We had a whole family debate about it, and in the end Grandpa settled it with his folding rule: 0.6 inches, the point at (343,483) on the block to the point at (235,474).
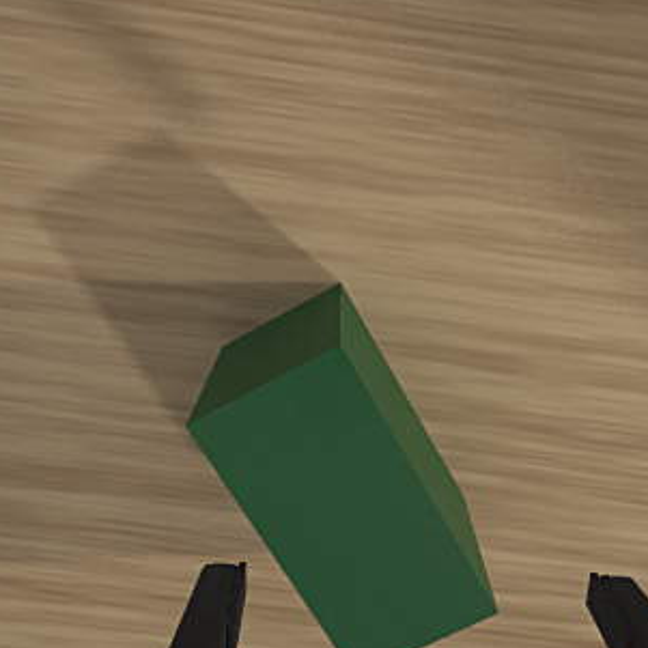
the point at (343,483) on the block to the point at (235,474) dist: 0.6 inches
